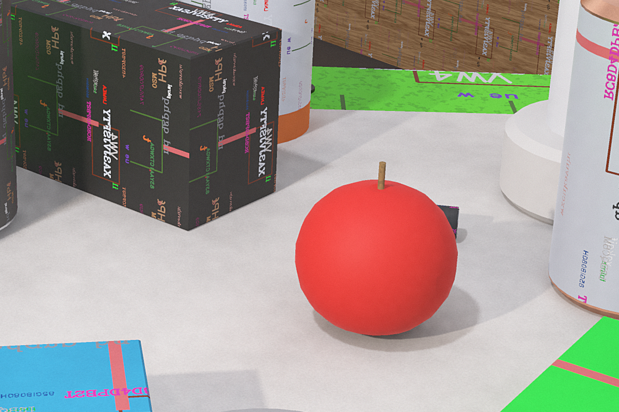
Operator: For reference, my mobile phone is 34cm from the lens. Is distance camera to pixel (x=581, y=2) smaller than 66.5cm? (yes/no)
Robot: yes
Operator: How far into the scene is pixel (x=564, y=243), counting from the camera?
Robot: roughly 59.1cm
